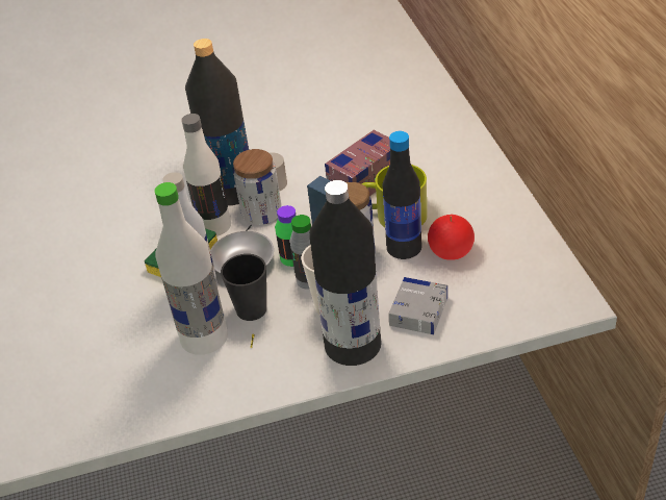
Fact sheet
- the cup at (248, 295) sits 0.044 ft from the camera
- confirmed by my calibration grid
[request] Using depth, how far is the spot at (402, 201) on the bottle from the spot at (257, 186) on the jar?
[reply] 1 ft
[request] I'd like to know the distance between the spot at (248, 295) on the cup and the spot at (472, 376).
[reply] 3 ft
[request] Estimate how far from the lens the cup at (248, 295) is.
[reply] I think there's been a mix-up: it looks like 5 ft, not 0.044 ft.
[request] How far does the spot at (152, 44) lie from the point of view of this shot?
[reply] 7 ft
